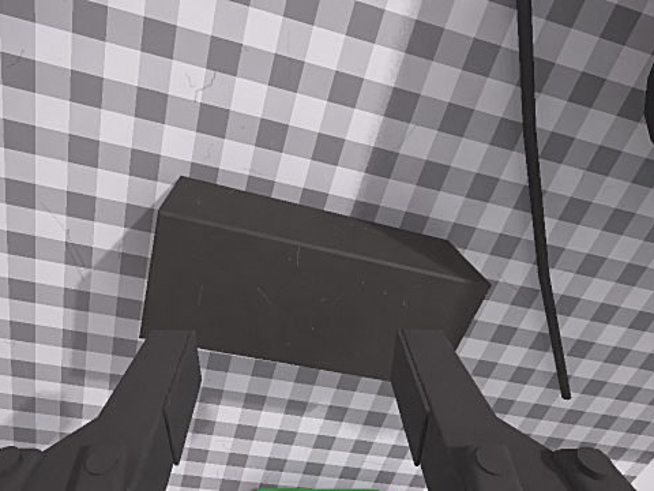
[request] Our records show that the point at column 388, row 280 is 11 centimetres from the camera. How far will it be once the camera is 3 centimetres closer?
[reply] 8 centimetres
